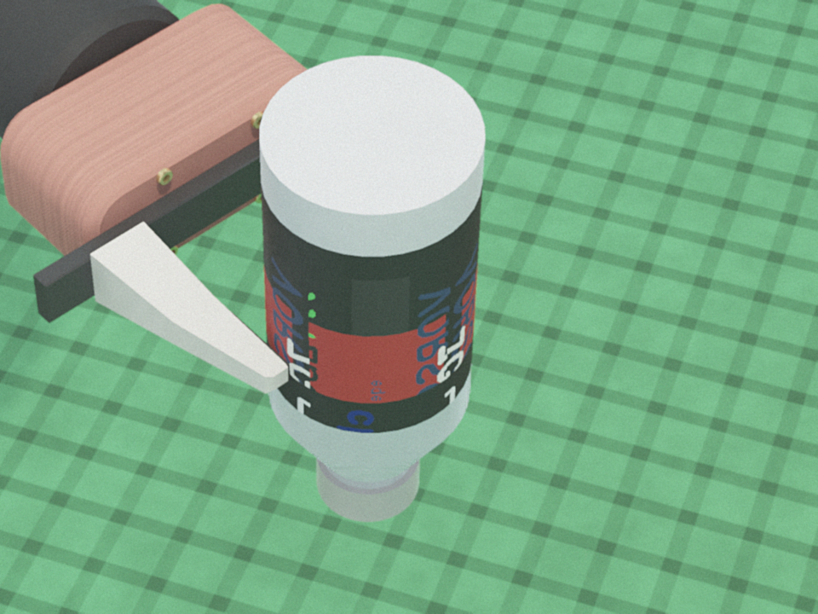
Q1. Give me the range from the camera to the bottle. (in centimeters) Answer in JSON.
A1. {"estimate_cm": 62.4}

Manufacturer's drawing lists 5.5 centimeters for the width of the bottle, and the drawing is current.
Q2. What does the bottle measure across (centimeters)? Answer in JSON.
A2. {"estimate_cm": 5.5}

